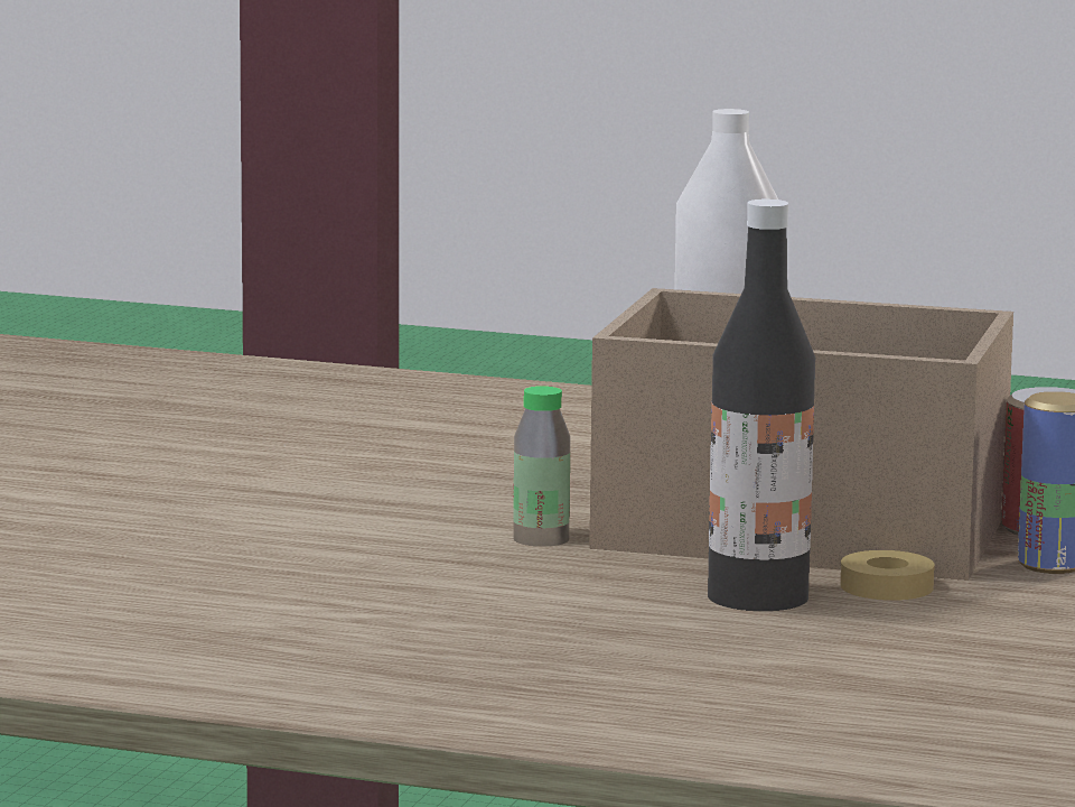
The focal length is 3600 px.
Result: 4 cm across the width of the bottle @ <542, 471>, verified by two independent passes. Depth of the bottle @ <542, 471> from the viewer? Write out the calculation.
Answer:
Physical size ≈ 4.0 cm (given)
Endpoints: (515, 465), (569, 466)
Size in the image = √((569 - 515)² + (466 - 465)²) = 54 px
Depth = focal length × physical size / size in the image = 3600 × 4.0 / 54 = 266.7 cm
